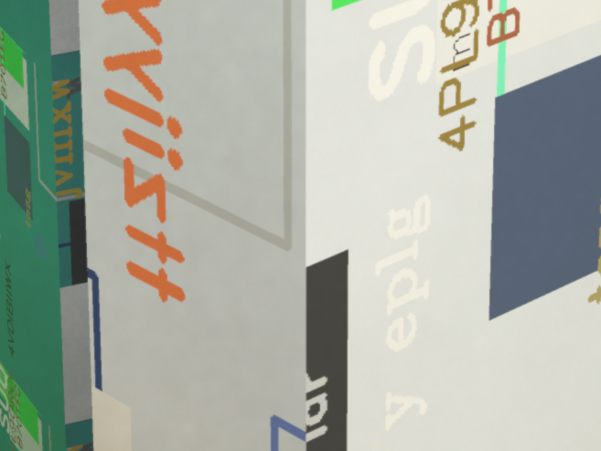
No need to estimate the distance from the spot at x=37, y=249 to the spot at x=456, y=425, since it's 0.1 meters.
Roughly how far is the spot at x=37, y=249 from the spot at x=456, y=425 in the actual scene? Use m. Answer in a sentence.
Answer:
Going straight from the spot at x=37, y=249 to the spot at x=456, y=425 covers 0.1 meters.
